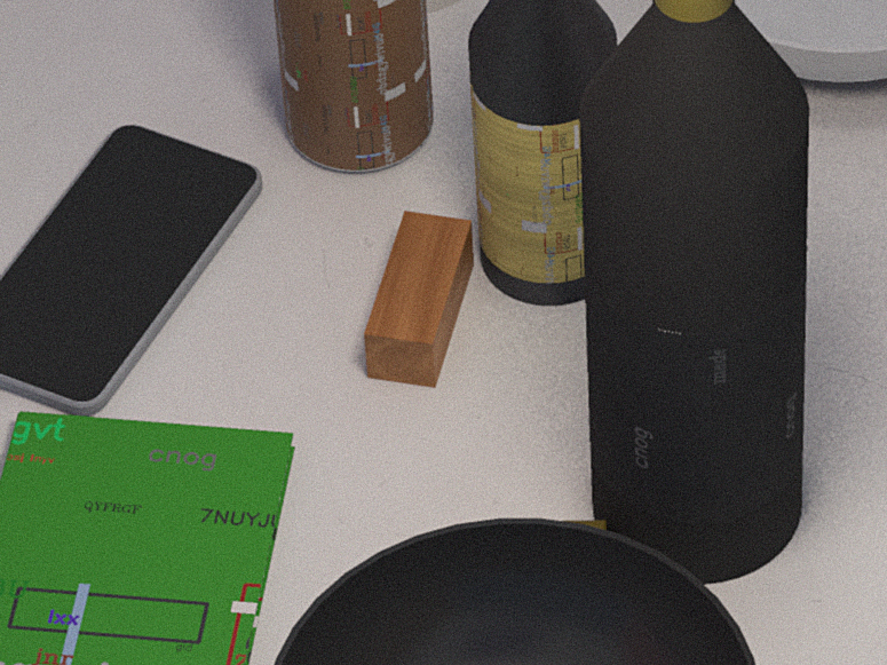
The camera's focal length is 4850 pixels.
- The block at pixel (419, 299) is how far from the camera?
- 2.06 m
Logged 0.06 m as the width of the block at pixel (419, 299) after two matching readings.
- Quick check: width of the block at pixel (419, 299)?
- 0.06 m
